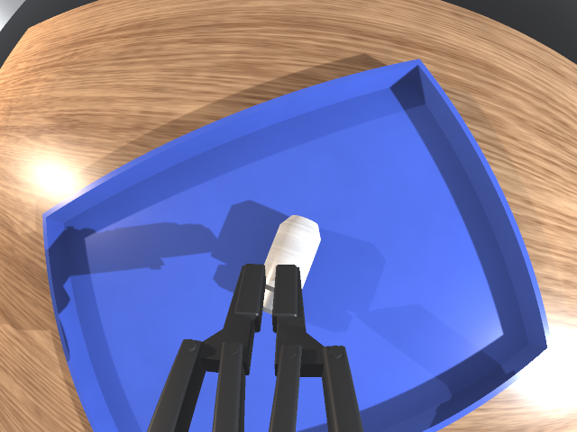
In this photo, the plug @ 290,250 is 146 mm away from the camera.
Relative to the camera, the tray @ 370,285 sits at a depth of 161 mm.
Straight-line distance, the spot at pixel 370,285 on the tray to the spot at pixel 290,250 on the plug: 56 mm.
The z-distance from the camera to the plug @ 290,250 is 146 mm.
